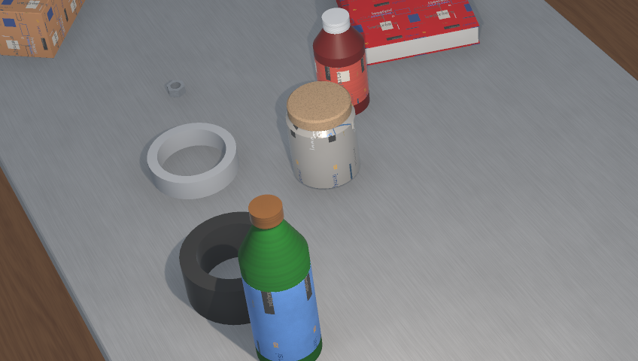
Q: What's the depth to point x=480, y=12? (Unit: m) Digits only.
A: 1.73
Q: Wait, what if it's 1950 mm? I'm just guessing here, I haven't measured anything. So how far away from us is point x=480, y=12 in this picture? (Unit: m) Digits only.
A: 1.73
